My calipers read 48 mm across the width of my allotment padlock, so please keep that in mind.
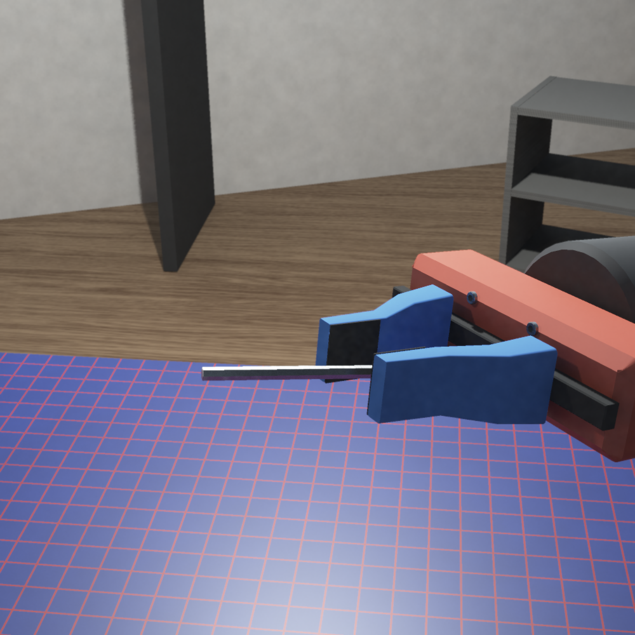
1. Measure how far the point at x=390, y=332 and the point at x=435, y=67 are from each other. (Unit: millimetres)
3037 mm
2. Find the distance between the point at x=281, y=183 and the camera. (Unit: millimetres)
3303 mm
